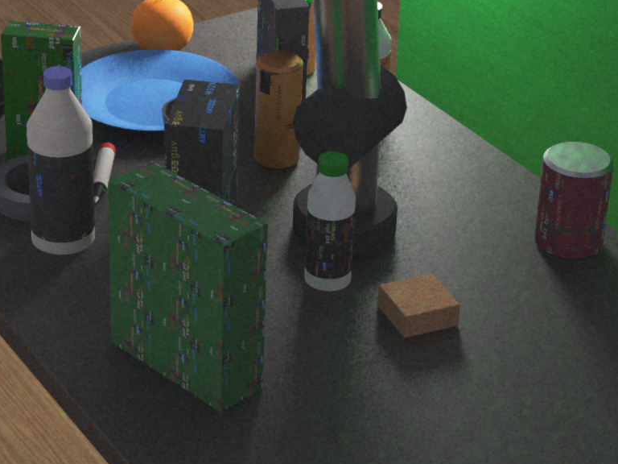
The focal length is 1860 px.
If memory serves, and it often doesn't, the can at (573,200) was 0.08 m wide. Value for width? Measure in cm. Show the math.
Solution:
Depth ≈ 199.0 cm
Endpoints: (539, 196), (607, 205)
Apparent size = √((607 − 539)² + (205 − 196)²) = 69 px
True size = depth × apparent size / focal length = 199.0 × 69 / 1860 = 7.4 cm
